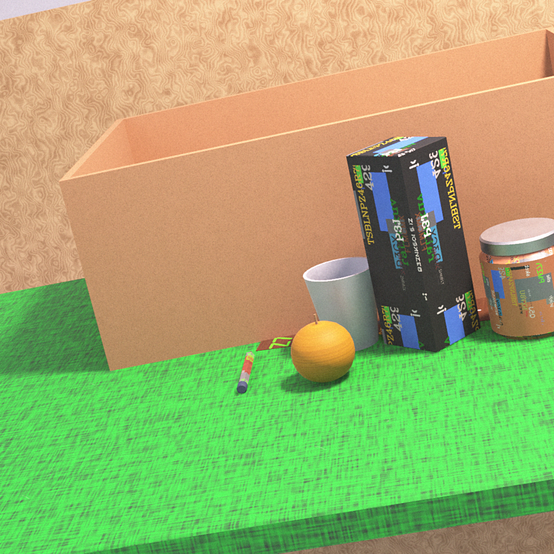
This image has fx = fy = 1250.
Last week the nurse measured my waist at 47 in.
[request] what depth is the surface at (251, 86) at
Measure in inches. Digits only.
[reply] 77
